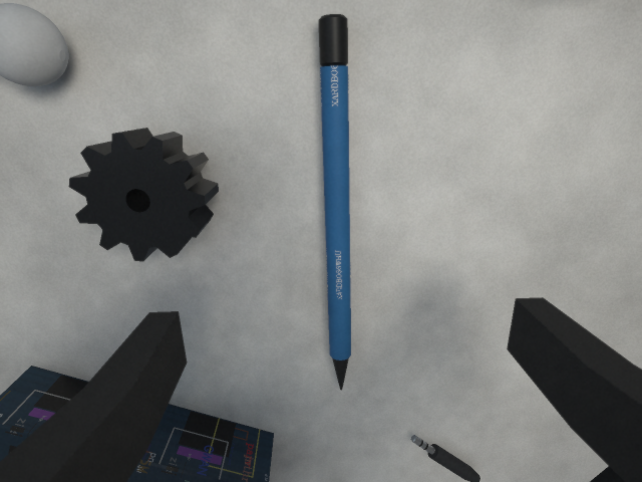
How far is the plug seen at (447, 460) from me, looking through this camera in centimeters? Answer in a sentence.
The depth of the plug seen at (447, 460) is 19 cm.
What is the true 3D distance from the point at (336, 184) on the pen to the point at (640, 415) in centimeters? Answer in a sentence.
The distance from the point at (336, 184) on the pen to the point at (640, 415) is 10 cm.
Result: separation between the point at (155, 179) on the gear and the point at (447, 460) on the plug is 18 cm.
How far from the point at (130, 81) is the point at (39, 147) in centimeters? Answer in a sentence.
The point at (39, 147) and the point at (130, 81) are 4 cm apart.
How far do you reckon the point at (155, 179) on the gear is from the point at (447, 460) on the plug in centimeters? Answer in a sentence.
The point at (155, 179) on the gear and the point at (447, 460) on the plug are 18 cm apart.
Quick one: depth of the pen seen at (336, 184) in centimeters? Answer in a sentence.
The z-distance from the camera to the pen seen at (336, 184) is 14 cm.
